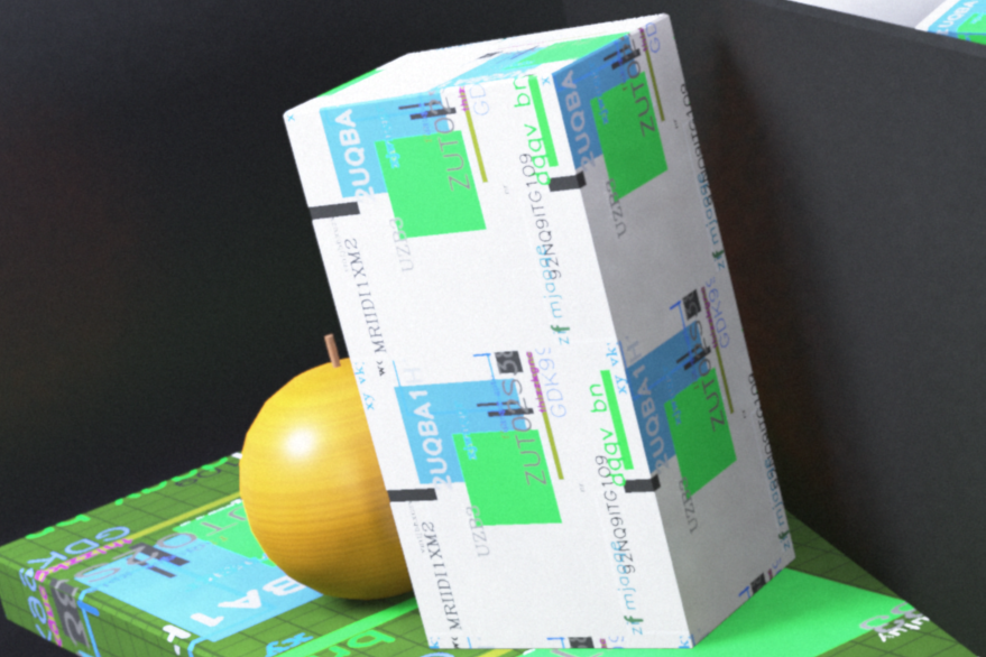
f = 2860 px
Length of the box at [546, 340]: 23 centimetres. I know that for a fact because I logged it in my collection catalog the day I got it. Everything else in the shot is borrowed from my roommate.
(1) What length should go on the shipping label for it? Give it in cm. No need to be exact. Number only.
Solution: 23
